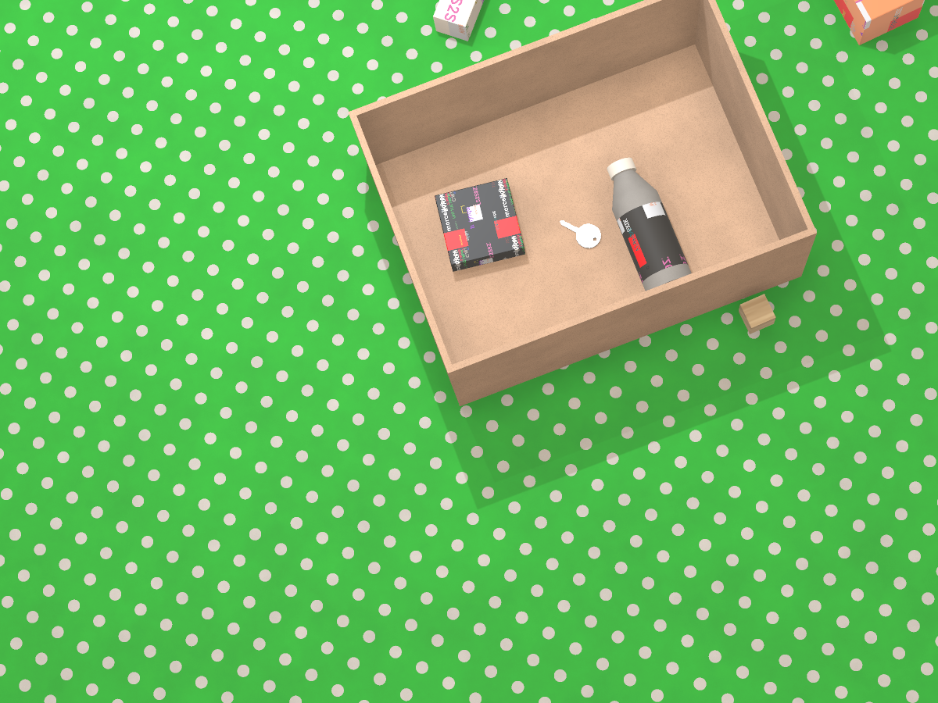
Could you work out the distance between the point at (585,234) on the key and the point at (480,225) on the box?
I get 0.12 metres.
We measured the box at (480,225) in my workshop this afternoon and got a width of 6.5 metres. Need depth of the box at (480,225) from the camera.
That's 2.21 metres.
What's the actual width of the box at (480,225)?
6.5 metres can't be right. It looks like about 0.08 metres.
